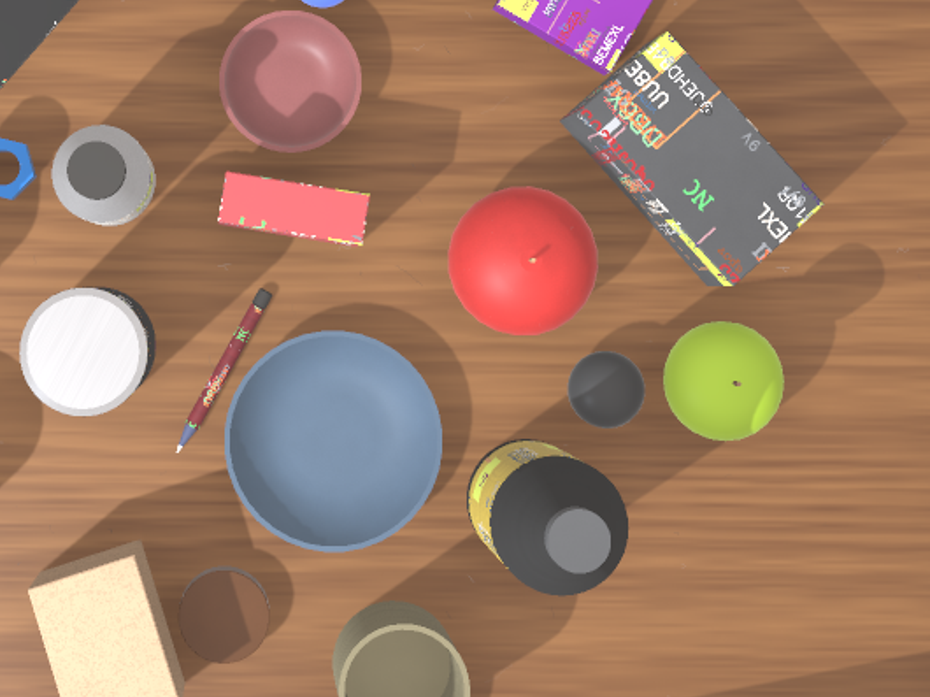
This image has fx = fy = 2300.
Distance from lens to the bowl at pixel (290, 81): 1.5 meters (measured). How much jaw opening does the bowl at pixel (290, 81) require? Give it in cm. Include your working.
Depth = 150.0 cm (from the question)
Endpoints: (220, 81), (360, 81)
Apparent size = 360 − 220 = 140 px
Real size = depth × apparent size / focal length = 150.0 × 140 / 2300 = 9.1 cm
